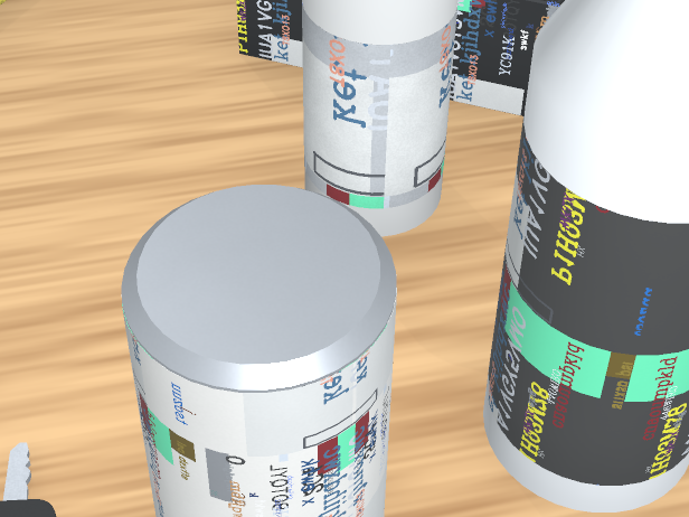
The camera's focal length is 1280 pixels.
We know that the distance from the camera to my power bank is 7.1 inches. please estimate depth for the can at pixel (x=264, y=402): approximately 11.4 inches
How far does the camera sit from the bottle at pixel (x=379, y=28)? approximately 16.3 inches
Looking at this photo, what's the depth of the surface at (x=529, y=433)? approximately 15.4 inches
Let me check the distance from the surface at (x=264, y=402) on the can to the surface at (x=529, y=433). approximately 5 inches
